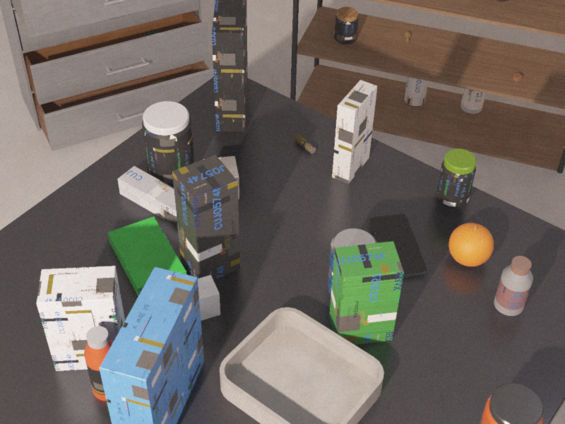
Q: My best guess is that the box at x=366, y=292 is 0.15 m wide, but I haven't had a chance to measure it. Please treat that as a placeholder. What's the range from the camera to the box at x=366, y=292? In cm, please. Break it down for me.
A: True size ≈ 10.2 cm
Edges: (332, 289), (399, 295)
Size in the image = √((399 - 332)² + (295 - 289)²) = 67 px
Focal length ≈ 870 px
Depth = focal length × true size / size in the image = 870 × 10.2 / 67 = 132.4 cm
